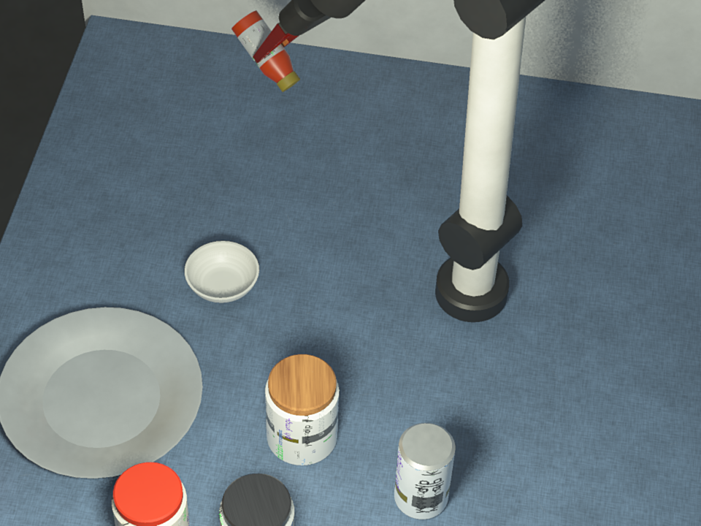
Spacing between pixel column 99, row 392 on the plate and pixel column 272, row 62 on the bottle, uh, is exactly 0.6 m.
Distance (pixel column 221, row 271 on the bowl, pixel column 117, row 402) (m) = 0.3
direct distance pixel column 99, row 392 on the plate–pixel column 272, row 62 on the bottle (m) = 0.6
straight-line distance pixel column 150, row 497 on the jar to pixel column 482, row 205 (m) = 0.7
